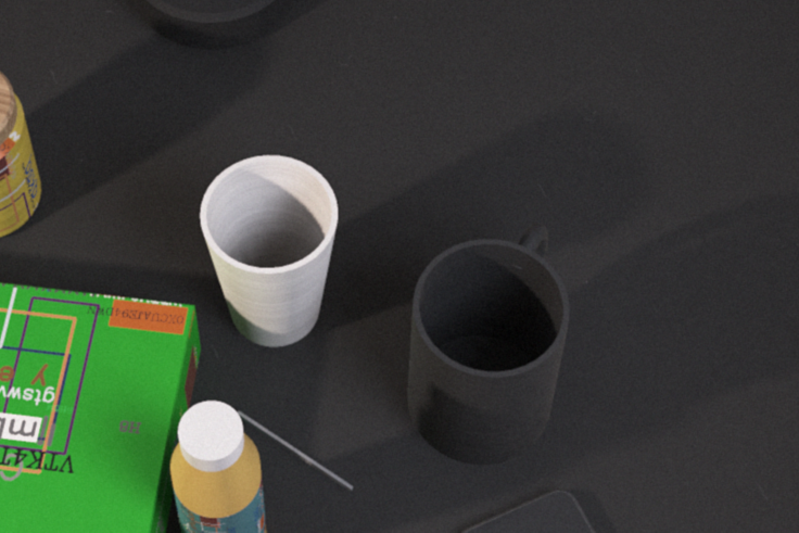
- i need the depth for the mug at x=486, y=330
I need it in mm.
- 1059 mm
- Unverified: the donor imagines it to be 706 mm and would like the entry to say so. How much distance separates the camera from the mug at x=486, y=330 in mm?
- 1059 mm
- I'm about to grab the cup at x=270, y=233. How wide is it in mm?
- 66 mm
